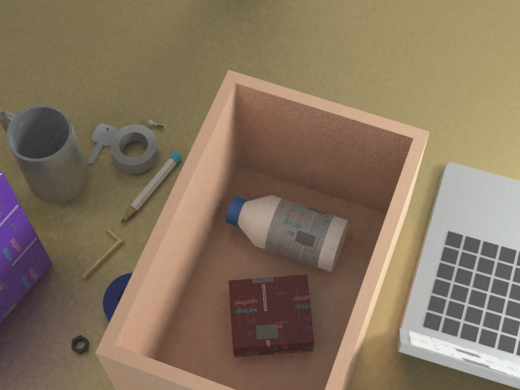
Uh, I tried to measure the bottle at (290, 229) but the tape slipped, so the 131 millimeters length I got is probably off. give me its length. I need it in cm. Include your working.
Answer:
Distance from the camera ~ 97.0 cm
Endpoints: (228, 208), (342, 246)
Span in pixels = sqrt((342 - 228)**2 + (246 - 208)**2) = 120 px
Focal length ~ 950 px
Actual span = distance from the camera * span in pixels / focal length = 97.0 * 120 / 950 = 12.3 cm
